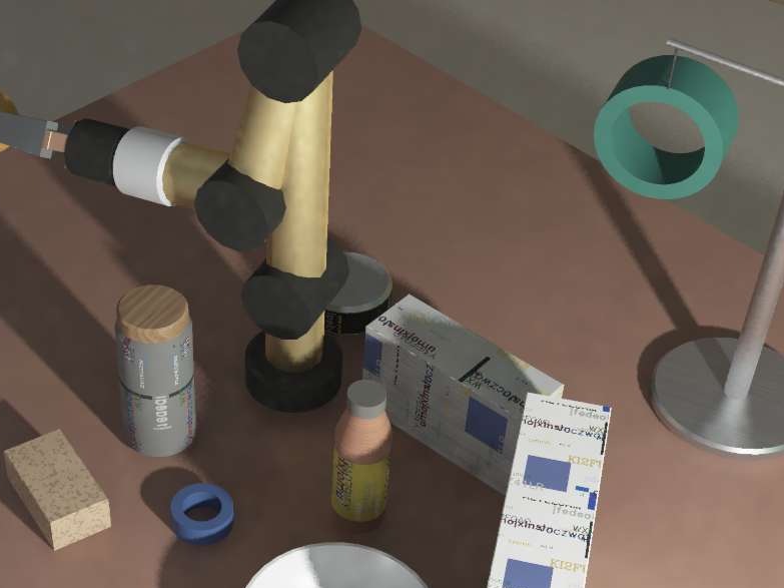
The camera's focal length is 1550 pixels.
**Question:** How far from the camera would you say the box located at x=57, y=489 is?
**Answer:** 1.245 m

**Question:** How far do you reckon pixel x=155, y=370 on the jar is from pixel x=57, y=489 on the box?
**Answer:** 0.124 m

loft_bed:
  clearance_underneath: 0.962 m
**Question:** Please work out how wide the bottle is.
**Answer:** 0.043 m

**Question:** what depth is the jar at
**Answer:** 1.237 m

